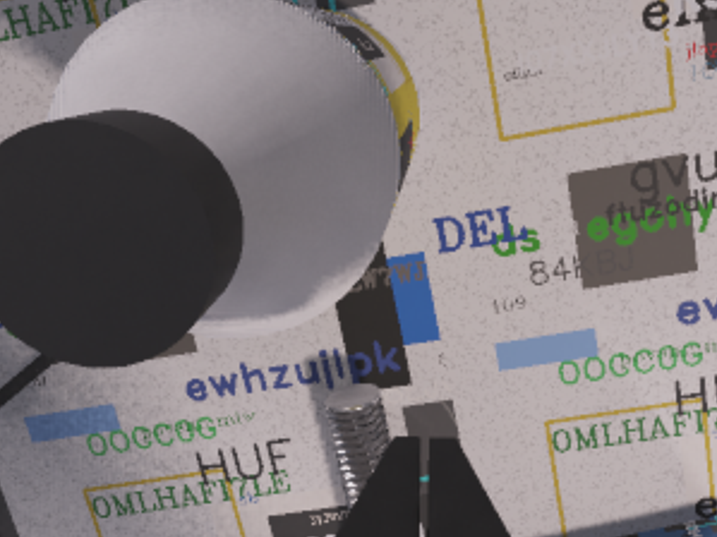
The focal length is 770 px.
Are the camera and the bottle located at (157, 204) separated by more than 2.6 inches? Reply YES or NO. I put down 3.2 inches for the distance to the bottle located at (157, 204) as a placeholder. YES
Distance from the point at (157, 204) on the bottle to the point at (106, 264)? around 0.4 inches
